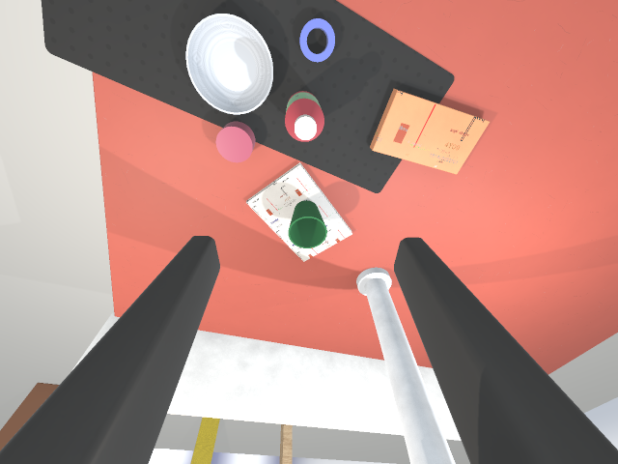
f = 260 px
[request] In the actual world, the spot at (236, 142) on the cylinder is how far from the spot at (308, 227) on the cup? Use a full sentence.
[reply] The vector from the spot at (236, 142) on the cylinder to the spot at (308, 227) on the cup has a length of 21.8 centimeters.
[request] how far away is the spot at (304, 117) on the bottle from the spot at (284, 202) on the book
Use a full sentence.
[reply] Measured point to point, the spot at (284, 202) on the book and the spot at (304, 117) on the bottle are 23.2 centimeters apart.
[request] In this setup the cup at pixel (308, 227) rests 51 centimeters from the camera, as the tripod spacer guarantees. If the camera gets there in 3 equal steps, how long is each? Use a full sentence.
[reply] That comes to 17 centimeters.
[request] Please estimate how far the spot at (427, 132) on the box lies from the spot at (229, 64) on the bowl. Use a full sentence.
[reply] A string stretched from the spot at (427, 132) on the box to the spot at (229, 64) on the bowl would measure 32.2 centimeters.
